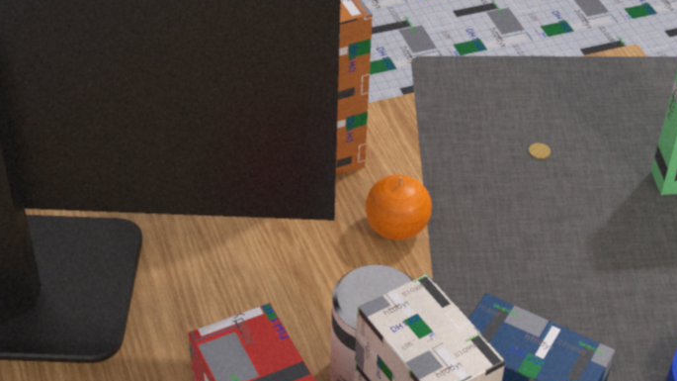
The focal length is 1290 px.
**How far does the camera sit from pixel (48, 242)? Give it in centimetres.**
122.4 centimeters

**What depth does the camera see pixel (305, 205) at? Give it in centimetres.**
110.3 centimeters

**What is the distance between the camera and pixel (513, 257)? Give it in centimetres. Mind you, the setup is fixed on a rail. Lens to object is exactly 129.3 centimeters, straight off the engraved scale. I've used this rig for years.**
129.3 centimeters

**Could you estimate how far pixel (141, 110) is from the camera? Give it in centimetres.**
108 centimeters

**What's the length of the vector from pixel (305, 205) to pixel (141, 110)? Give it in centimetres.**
17.4 centimeters

